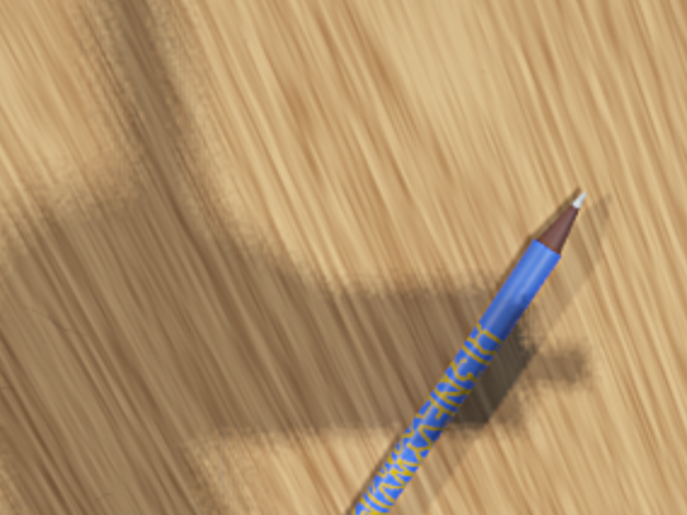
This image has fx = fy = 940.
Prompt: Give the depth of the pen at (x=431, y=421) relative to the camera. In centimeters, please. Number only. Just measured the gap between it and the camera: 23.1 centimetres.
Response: 23.1

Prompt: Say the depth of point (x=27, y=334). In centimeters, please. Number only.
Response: 24.2

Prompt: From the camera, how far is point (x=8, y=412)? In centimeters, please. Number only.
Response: 24.7

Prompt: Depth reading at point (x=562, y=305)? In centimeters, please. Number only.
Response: 23.1

